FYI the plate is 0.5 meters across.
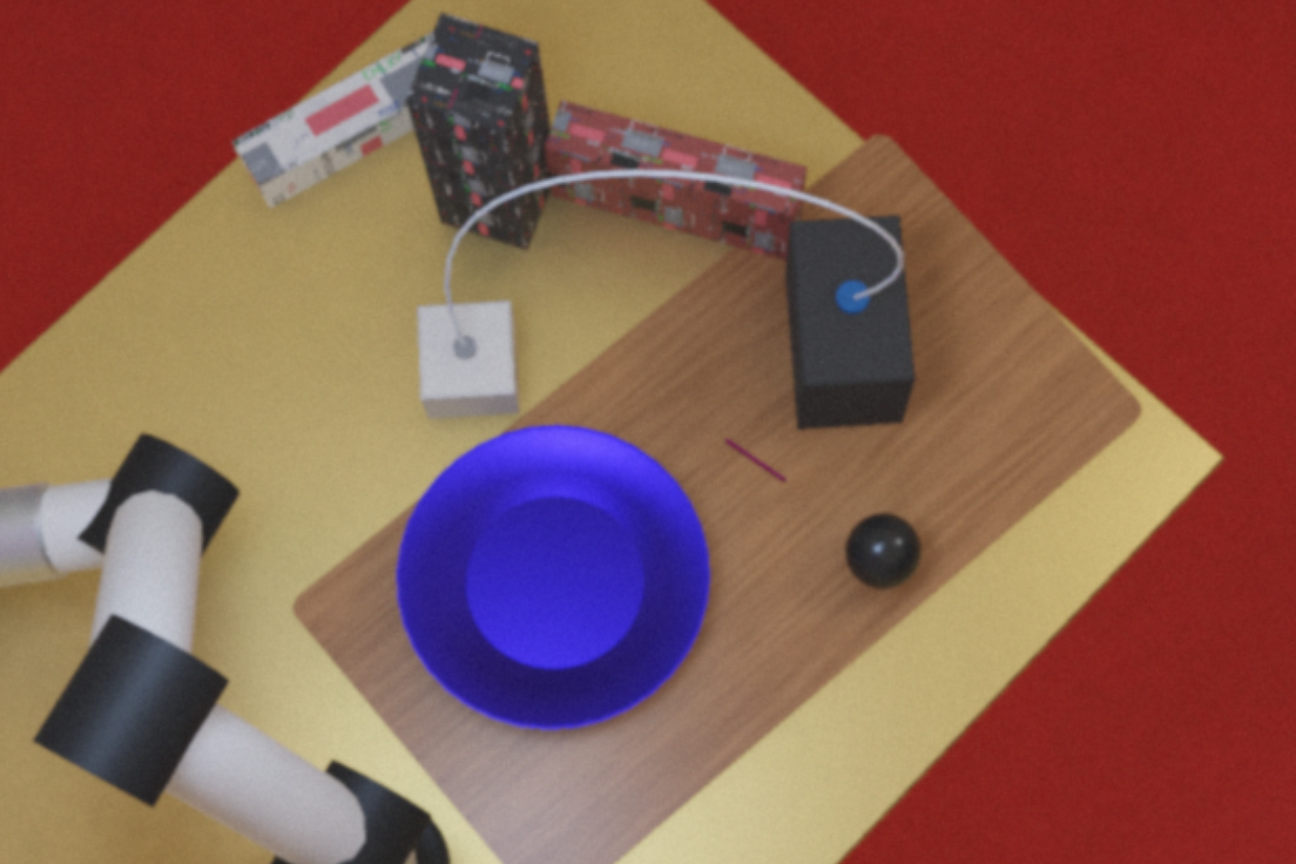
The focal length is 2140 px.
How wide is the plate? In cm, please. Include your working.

Actual size ≈ 50.0 cm (your figure)
Answer: 50.0 cm
